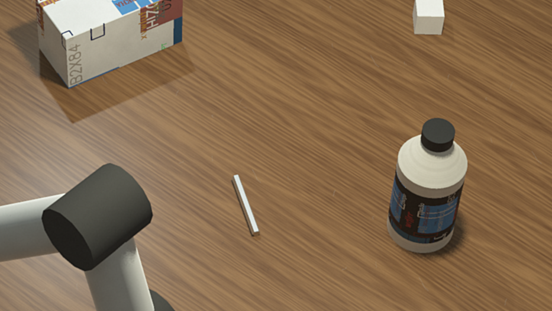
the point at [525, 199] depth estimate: 1.7 meters.
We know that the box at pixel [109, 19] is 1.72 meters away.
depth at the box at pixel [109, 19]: 1.72 meters.
